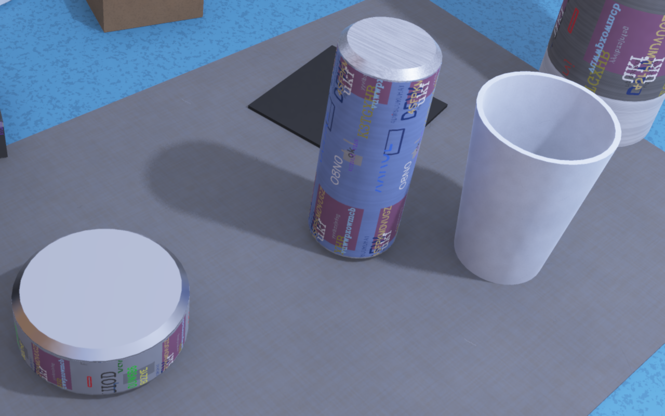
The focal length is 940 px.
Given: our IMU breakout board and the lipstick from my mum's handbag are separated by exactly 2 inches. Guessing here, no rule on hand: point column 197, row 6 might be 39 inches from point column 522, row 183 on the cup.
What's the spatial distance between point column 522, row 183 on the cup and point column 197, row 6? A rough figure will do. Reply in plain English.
Straight-line distance, point column 522, row 183 on the cup to point column 197, row 6: 13 inches.
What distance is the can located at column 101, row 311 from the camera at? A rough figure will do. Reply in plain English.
The can located at column 101, row 311 has a depth from the camera of 18 inches.
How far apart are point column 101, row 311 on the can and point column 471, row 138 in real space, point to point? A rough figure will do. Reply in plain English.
From point column 101, row 311 on the can to point column 471, row 138 it is 8 inches.
